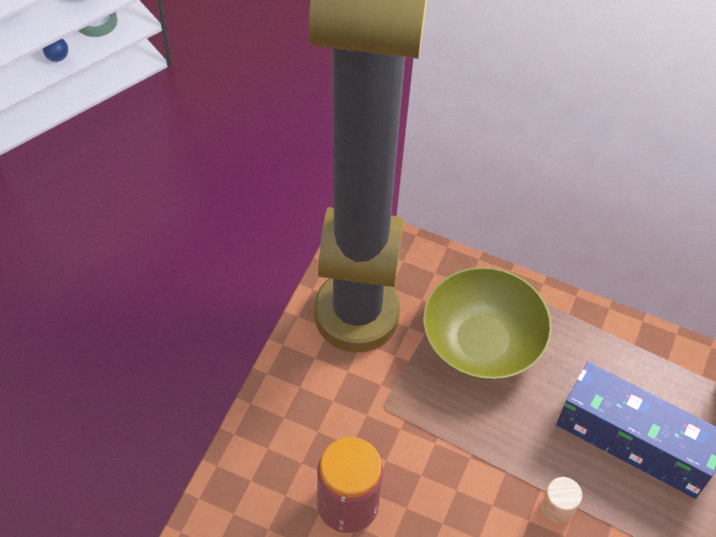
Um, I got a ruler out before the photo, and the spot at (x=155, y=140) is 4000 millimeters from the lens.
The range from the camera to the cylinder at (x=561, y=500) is 2061 millimeters.
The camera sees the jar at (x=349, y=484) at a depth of 1943 millimeters.
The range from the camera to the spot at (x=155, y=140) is 4000 millimeters.
